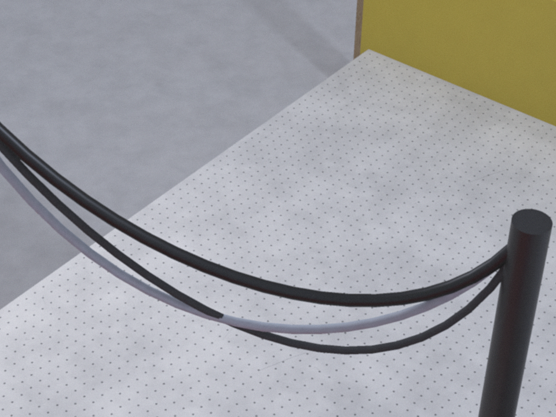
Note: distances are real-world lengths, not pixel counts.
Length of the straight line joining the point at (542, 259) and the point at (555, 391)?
Roughly 391 millimetres in a straight line.

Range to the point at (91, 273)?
Around 1220 millimetres.

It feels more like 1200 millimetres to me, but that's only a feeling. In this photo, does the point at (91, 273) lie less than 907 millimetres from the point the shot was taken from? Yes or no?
No.

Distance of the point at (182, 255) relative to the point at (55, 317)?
Just about 401 millimetres.

